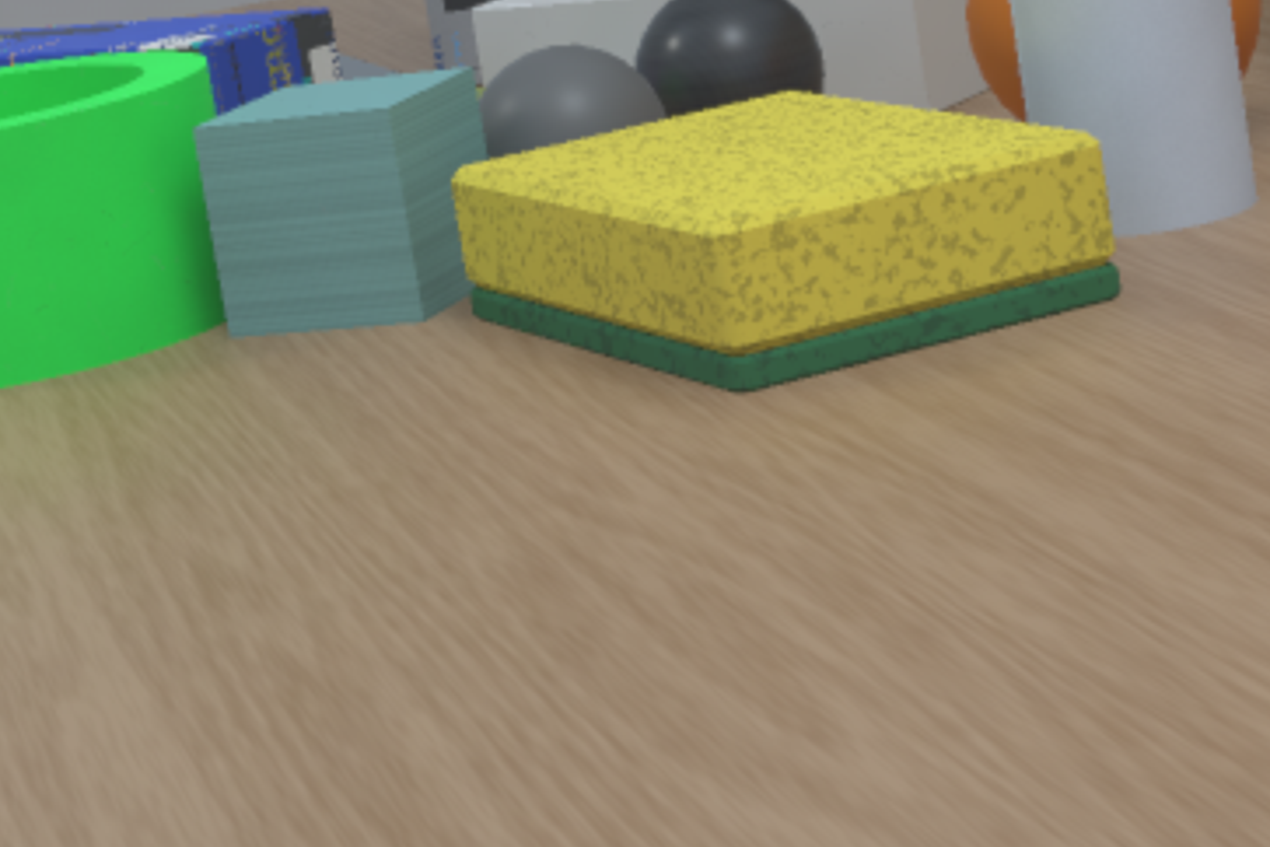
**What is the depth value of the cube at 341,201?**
81.6 cm

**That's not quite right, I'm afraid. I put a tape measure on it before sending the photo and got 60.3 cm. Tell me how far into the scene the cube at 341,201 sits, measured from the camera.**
60.3 cm

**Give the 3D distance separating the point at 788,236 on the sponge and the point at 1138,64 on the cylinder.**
7.5 cm

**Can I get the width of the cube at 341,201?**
3.4 cm

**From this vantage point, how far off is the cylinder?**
57.2 cm

